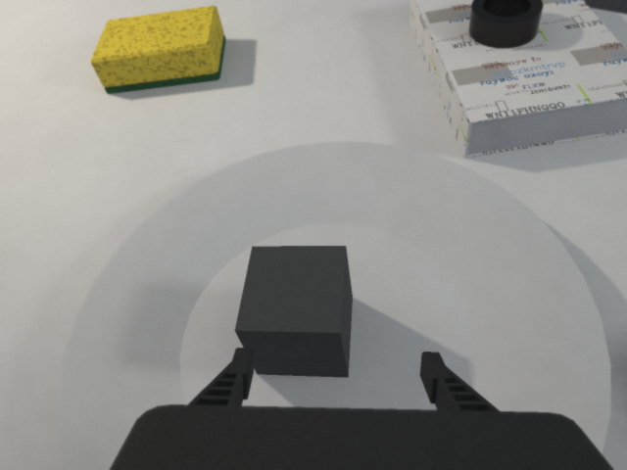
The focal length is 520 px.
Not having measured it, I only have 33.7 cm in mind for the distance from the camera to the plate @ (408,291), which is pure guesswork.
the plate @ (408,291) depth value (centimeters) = 28.6
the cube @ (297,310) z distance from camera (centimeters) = 23.2
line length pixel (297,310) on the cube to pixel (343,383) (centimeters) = 5.2
